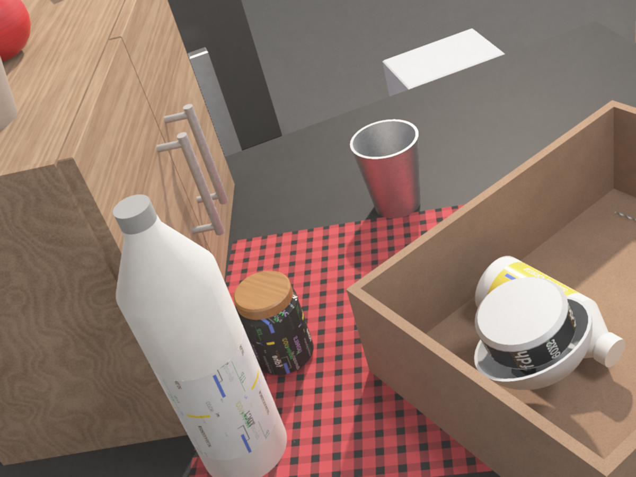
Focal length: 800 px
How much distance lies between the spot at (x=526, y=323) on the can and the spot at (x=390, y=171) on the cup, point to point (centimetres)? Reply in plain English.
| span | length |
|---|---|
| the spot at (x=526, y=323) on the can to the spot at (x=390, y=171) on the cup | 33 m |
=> Roughly 33.1cm. The 33 m figure must have the wrong number or unit.
